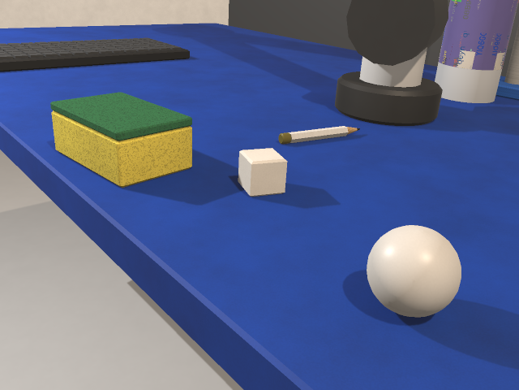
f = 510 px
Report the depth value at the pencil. The pencil sits 0.45 meters from the camera.
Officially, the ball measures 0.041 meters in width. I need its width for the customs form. The span of the ball from edge to edge is 0.041 meters.
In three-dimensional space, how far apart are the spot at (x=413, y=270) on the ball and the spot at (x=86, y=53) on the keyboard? The segment joining the spot at (x=413, y=270) on the ball and the spot at (x=86, y=53) on the keyboard has a length of 0.681 meters.
